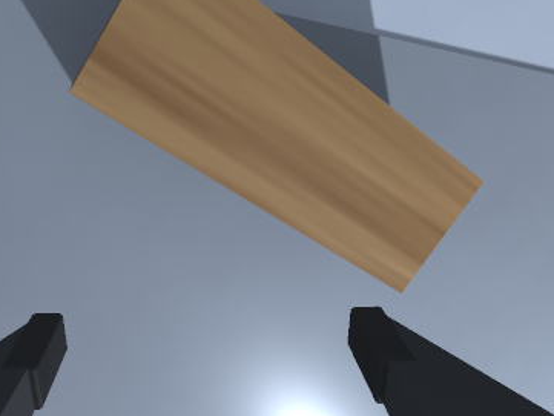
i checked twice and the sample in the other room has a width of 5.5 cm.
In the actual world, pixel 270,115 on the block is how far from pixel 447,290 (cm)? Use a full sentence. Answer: Going straight from pixel 270,115 on the block to pixel 447,290 covers 15.3 cm.
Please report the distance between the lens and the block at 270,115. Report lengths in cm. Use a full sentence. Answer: The distance between the lens and the block at 270,115 is 13.5 cm.
